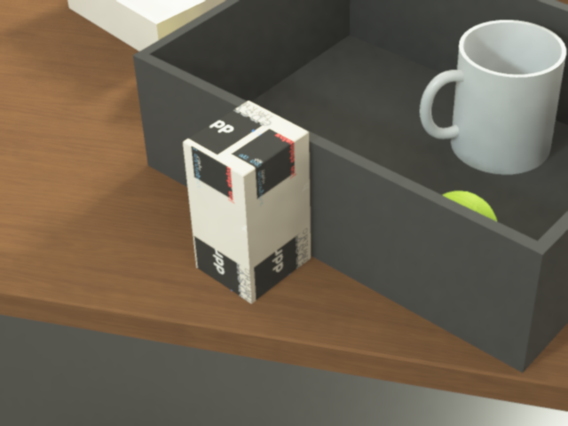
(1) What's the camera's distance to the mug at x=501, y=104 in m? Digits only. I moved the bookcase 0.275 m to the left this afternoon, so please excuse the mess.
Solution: 0.953
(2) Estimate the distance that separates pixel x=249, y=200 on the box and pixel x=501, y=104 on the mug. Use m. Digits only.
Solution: 0.262
